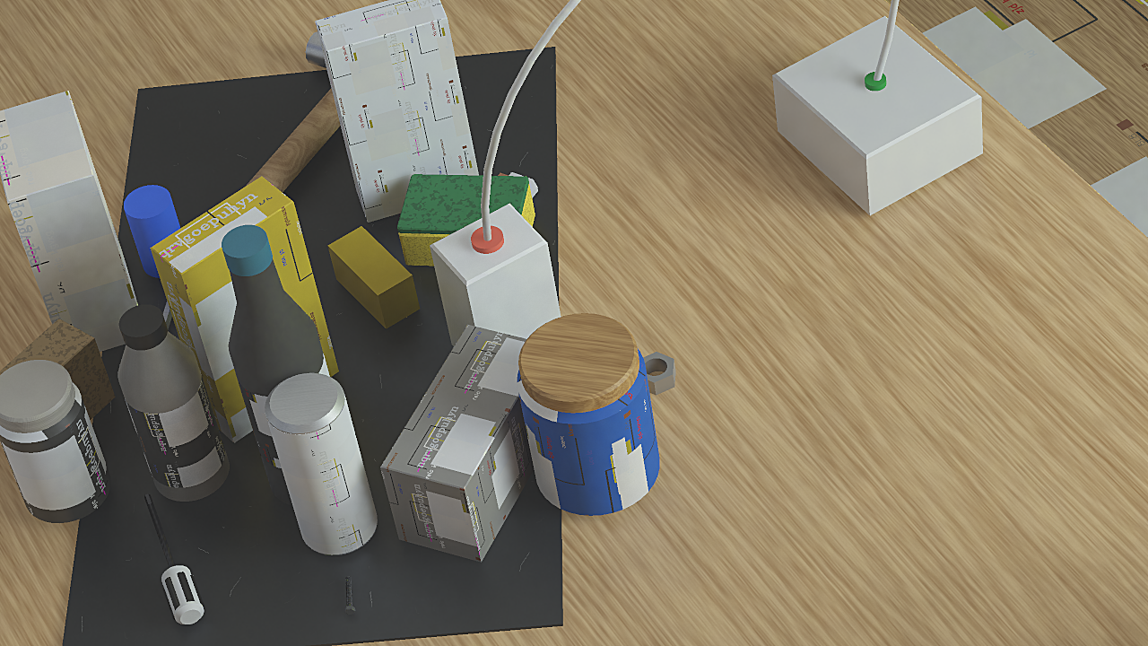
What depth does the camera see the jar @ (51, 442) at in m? 1.96 m
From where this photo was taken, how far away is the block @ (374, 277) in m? 2.1 m
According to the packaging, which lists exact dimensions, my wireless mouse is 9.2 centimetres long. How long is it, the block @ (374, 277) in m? 0.08 m
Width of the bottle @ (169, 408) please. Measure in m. 0.05 m
